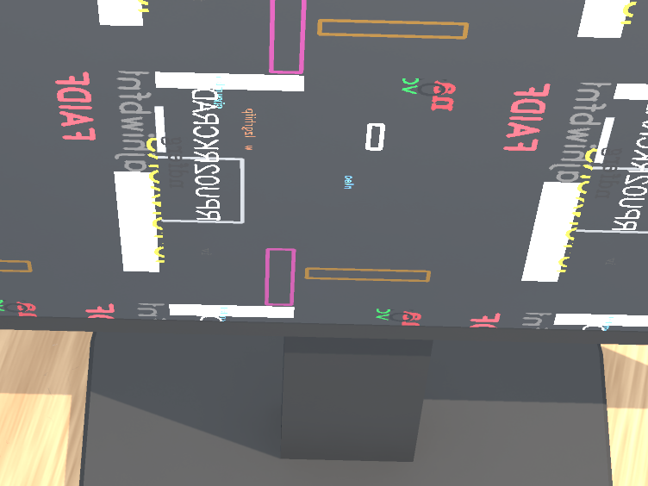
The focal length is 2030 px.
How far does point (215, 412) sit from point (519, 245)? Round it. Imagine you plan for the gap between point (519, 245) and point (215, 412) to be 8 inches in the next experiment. 9 inches
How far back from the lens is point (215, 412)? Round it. 33 inches
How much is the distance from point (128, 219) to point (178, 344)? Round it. 8 inches
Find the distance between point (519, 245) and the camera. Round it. 27 inches
